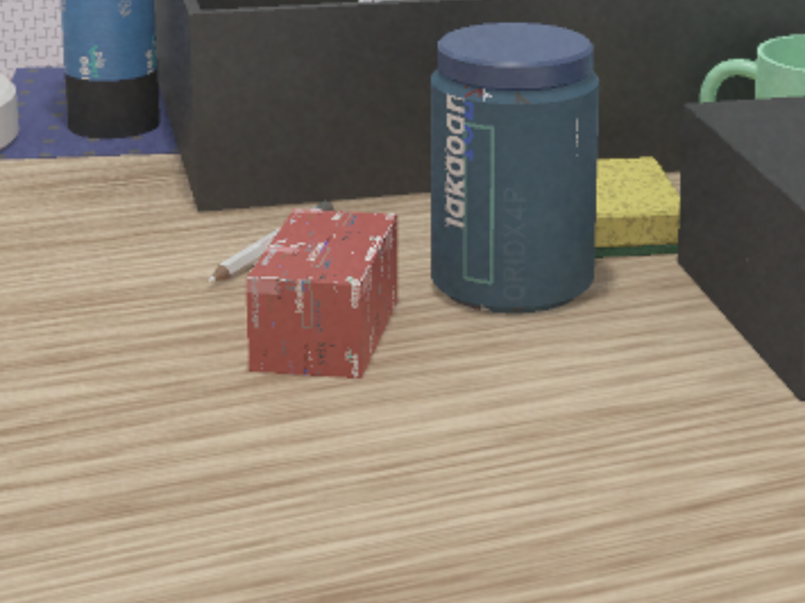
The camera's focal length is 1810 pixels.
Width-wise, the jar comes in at 8.4 cm.
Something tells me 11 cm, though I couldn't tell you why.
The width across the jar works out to 8.4 cm.
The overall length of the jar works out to 15 cm.
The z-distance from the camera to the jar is 90.4 cm.
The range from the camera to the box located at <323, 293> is 84.6 cm.
